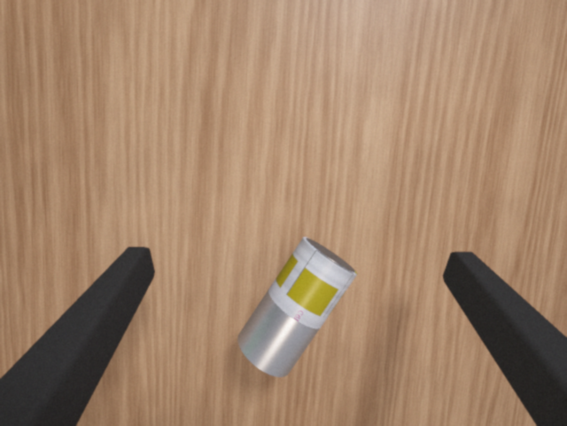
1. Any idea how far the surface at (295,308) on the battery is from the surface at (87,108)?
~11.5 cm
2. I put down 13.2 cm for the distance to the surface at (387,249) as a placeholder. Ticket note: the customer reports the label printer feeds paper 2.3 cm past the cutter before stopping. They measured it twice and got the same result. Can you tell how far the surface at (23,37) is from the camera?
~12.4 cm
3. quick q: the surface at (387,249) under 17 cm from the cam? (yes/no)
yes
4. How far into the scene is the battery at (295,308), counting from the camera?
~11.7 cm
